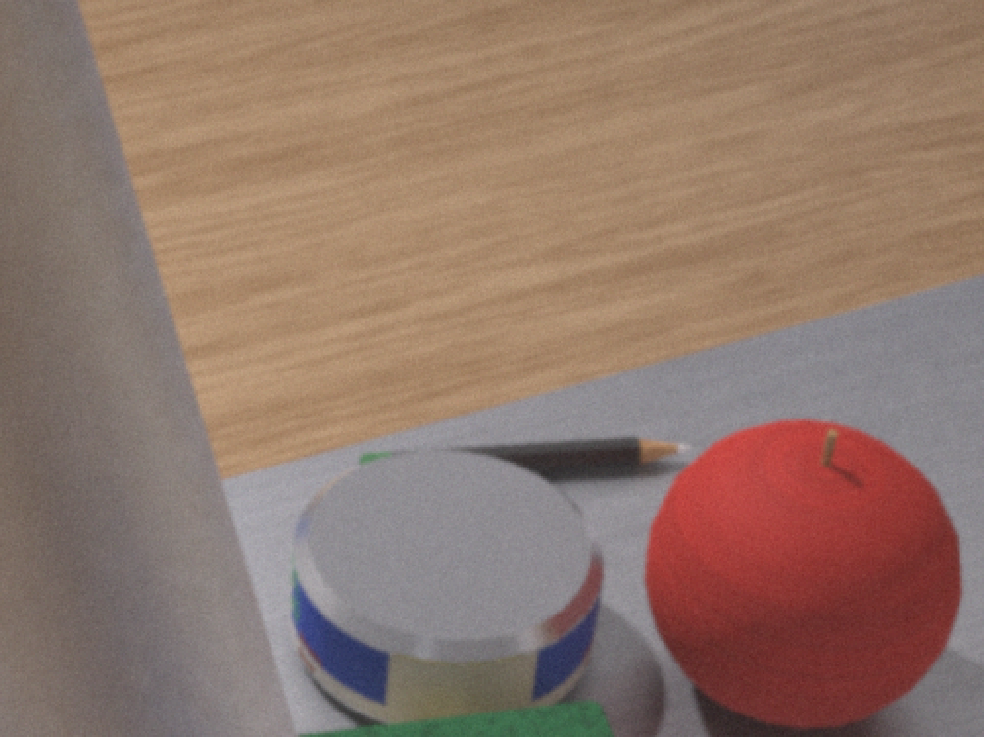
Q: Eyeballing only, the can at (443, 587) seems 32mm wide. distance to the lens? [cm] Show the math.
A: True size ≈ 8.3 cm
Endpoints: (291, 587), (600, 587)
Size in the image = 600 - 291 = 309 px
Focal length ≈ 2460 px
Depth = focal length × true size / size in the image = 2460 × 8.3 / 309 = 66.1 cm
